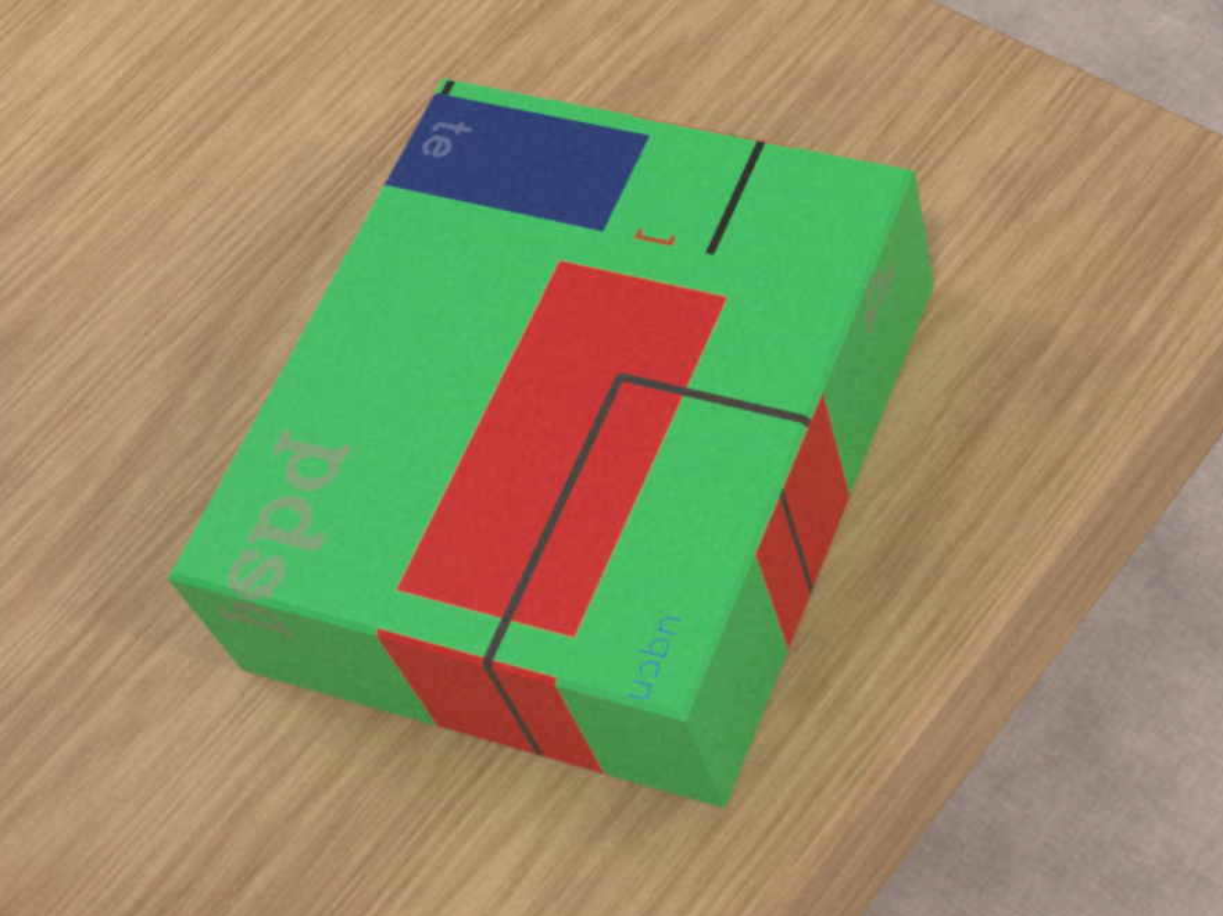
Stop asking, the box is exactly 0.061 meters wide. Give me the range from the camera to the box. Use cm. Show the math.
Physical span ~ 6.1 cm (as stated)
Endpoints: (313, 314), (837, 524)
Span in the image = sqrt((837 - 313)**2 + (524 - 314)**2) = 565 px
Focal length ~ 2260 px
Distance = focal length * physical span / span in the image = 2260 * 6.1 / 565 = 24.4 cm
